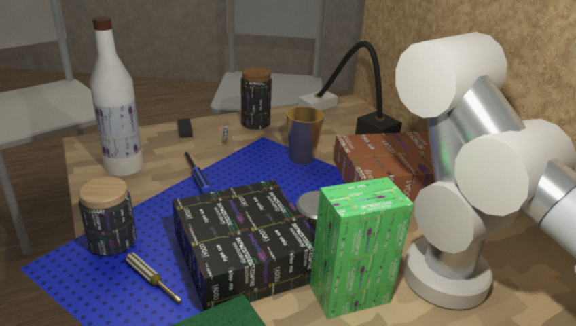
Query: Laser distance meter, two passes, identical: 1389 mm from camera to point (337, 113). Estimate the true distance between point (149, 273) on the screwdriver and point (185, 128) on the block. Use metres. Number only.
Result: 0.536
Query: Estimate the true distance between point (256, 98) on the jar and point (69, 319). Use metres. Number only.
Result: 1.071
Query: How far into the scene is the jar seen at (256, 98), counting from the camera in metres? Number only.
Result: 1.212
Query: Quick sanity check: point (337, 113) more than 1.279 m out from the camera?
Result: Yes.
